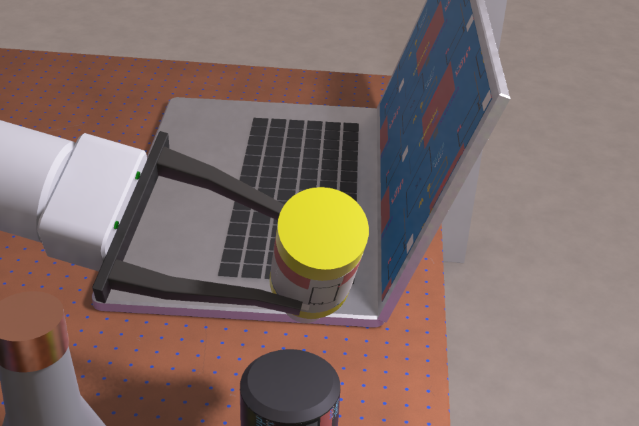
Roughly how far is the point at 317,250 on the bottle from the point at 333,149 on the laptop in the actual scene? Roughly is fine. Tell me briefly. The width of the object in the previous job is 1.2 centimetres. 44 centimetres or so.
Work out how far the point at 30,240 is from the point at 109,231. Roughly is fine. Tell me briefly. Roughly 31 centimetres in a straight line.
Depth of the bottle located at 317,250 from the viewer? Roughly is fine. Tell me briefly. Roughly 47 centimetres from the viewpoint.
